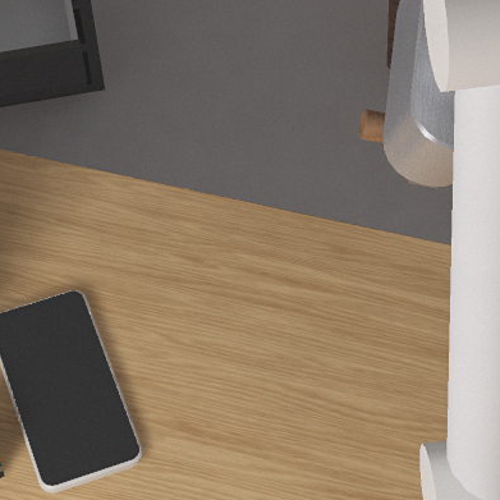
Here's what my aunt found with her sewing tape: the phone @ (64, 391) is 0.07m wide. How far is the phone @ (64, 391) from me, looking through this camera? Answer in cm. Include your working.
True size ≈ 7.0 cm (from the question)
Edges: (15, 406), (114, 373)
Size in the image = √((114 − 15)² + (406 − 373)²) = 104 px
Focal length ≈ 1790 px
Distance = focal length × true size / size in the image = 1790 × 7.0 / 104 = 120.5 cm
